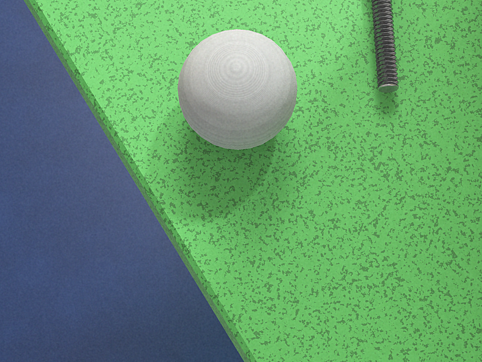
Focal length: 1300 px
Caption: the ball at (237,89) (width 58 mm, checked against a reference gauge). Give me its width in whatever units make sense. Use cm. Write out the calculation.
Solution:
Physical size = 5.8 cm (from the question)
No estimate is needed, so the answer is 5.8 cm.
